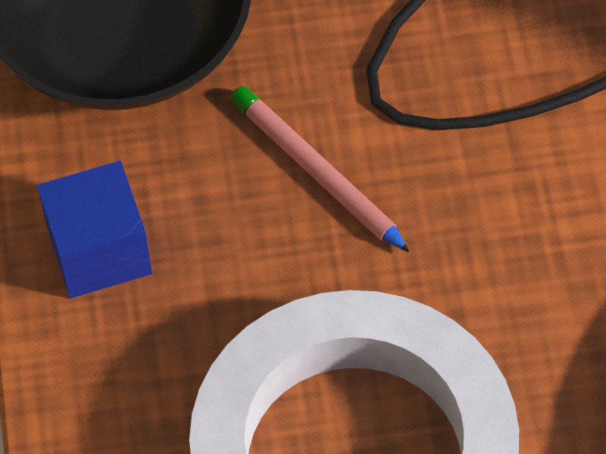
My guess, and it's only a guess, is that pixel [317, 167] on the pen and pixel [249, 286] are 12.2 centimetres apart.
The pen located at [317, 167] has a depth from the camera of 89.1 centimetres.
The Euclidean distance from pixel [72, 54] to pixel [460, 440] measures 22.4 centimetres.
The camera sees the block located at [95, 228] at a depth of 85.2 centimetres.
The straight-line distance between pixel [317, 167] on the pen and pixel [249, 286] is 5.4 centimetres.
